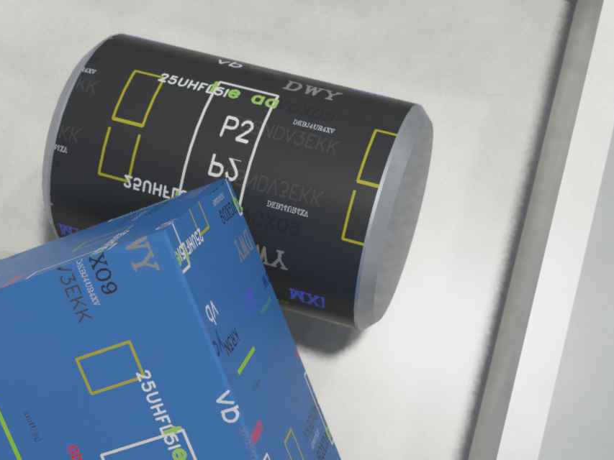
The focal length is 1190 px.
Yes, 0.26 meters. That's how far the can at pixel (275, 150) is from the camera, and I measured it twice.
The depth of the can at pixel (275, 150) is 0.26 meters.
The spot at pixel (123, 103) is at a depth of 0.27 meters.
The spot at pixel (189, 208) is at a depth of 0.23 meters.
